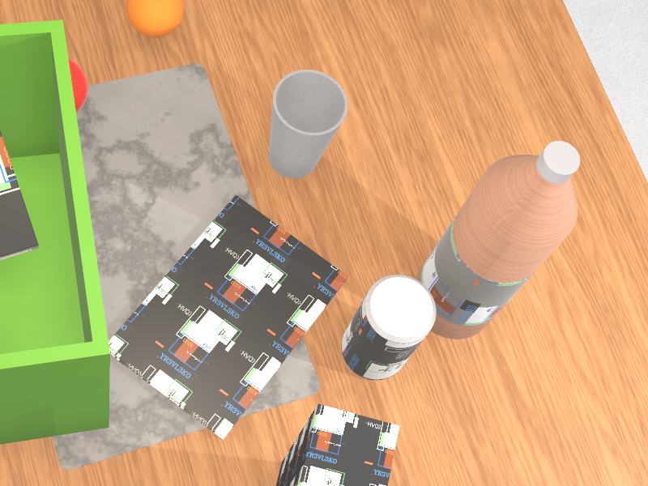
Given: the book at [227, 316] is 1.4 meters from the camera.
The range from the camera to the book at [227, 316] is 1.4 meters.
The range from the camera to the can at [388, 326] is 1.28 meters.
